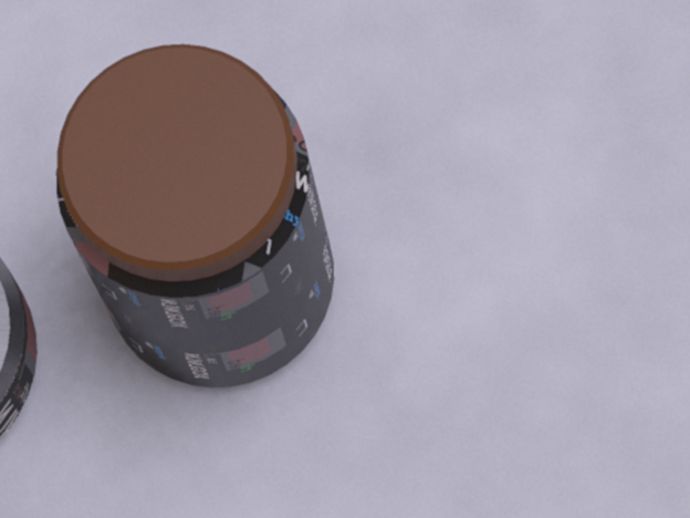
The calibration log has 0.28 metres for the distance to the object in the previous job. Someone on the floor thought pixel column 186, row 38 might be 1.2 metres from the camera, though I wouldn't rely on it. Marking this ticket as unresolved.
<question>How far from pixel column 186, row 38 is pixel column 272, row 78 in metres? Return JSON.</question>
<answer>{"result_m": 0.034}</answer>
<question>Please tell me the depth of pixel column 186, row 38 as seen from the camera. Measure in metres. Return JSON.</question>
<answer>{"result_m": 1.056}</answer>
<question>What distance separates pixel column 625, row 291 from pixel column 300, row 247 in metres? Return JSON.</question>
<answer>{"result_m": 0.137}</answer>
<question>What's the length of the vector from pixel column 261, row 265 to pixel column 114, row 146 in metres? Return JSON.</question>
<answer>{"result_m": 0.056}</answer>
